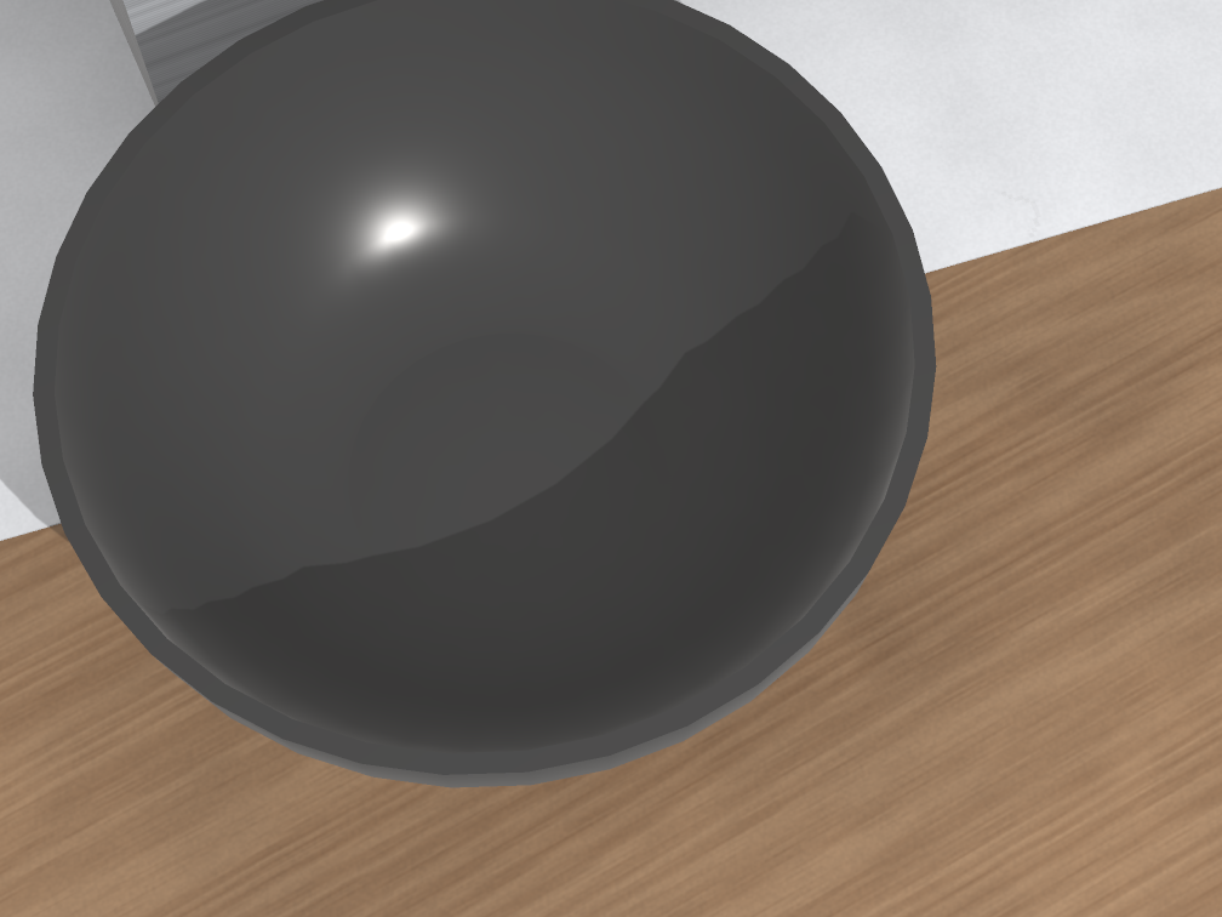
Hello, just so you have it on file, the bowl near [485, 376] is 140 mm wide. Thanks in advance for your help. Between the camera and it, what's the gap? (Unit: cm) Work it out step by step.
Actual size ≈ 14.0 cm (given)
Opposite edges: (101, 173), (867, 574)
Size in the image = sqrt((867 - 101)^2 + (574 - 173)^2) = 865 px
Focal length ≈ 2810 px
Distance from the camera = focal length * actual size / size in the image = 2810 * 14.0 / 865 = 45.5 cm
